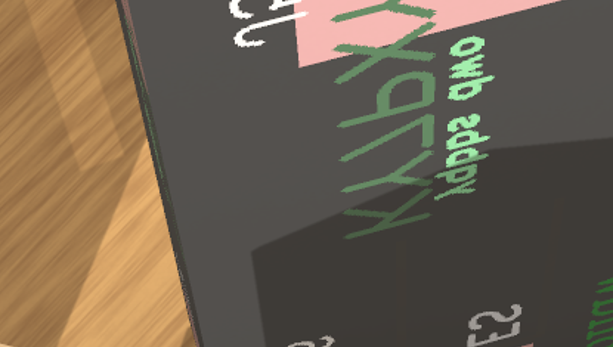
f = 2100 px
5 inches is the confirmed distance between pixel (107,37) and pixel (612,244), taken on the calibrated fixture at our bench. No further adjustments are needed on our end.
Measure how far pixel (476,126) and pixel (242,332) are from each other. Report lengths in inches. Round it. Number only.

2

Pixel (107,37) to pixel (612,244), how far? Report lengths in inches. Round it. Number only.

5

